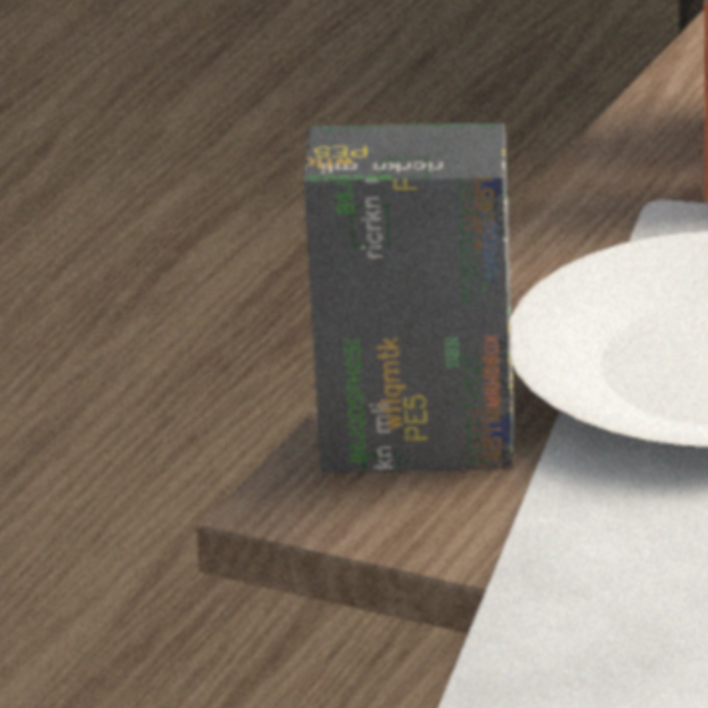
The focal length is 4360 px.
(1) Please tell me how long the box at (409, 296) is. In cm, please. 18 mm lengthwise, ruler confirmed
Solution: That 18 mm doesn't fit this picture. I'd estimate 18 centimetres.
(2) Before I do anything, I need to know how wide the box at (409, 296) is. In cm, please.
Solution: 10 centimetres
